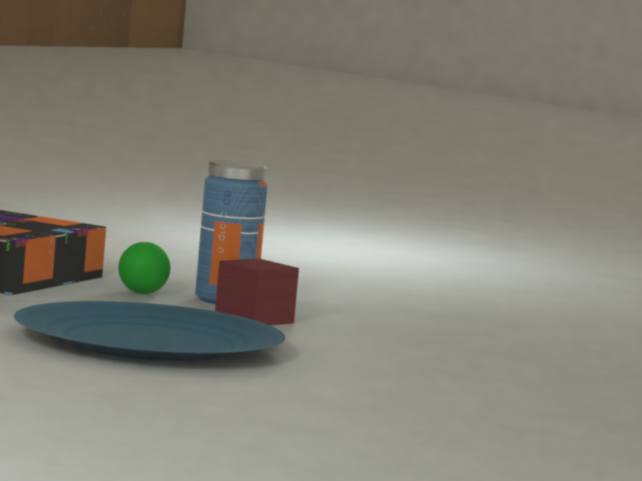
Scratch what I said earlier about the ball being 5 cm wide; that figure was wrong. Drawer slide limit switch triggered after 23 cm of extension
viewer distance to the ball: 283 cm.
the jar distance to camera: 281 cm.
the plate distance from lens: 262 cm.
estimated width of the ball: 6 cm.
